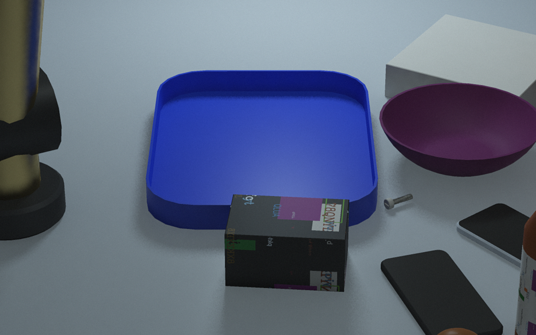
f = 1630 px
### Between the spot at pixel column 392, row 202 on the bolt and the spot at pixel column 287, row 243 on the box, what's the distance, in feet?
0.6 ft

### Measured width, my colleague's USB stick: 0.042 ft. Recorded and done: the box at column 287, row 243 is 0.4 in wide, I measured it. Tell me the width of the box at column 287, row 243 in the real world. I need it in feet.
Roughly 0.4 ft. The 0.4 in figure must have the wrong number or unit.

